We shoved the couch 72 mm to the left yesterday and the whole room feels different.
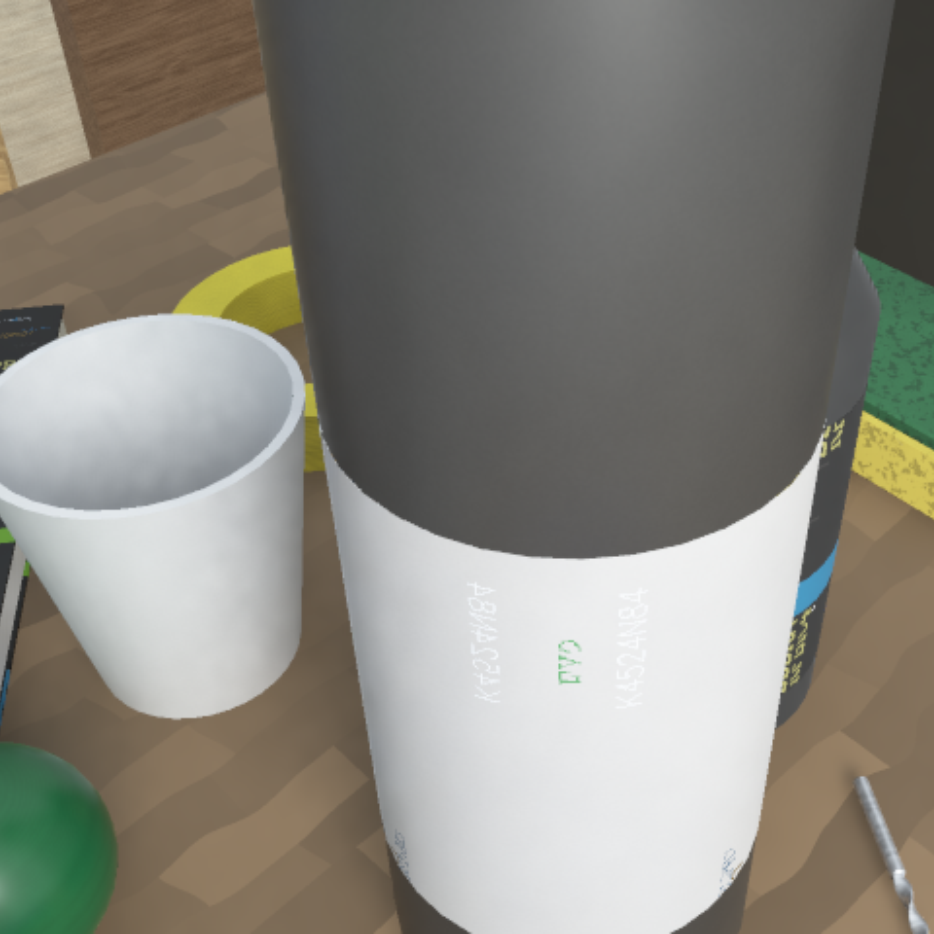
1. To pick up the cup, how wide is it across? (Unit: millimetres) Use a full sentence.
The width of the cup is 77 mm.
